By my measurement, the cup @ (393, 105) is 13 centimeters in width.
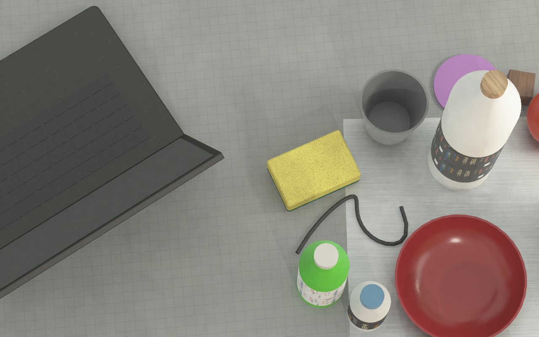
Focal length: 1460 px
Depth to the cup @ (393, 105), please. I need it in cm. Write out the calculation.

Actual size = 13.0 cm (your figure)
Edges: (366, 127), (418, 79)
Size in pixels = √((418 − 366)² + (127 − 79)²) = 71 px
Distance = focal length × actual size ÷ size in pixels = 1460 × 13.0 ÷ 71 = 267.3 cm
